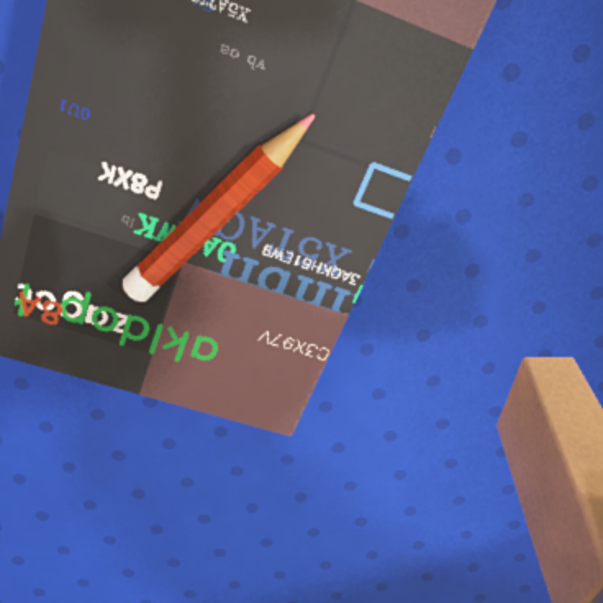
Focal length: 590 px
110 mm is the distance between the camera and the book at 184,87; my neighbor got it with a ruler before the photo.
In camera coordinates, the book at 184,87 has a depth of 110 mm.
